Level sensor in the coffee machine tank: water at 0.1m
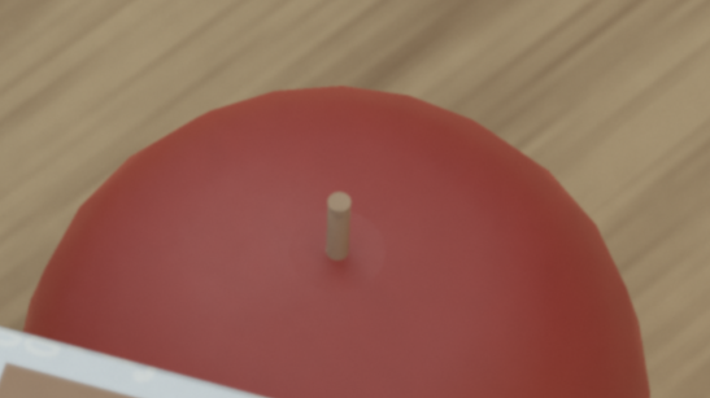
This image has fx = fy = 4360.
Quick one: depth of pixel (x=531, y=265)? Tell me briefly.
The distance from the camera to pixel (x=531, y=265) is 0.487m.
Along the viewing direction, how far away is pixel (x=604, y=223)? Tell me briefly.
Pixel (x=604, y=223) sits 0.564m from the camera.
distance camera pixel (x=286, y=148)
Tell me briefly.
Pixel (x=286, y=148) is at a depth of 0.491m.
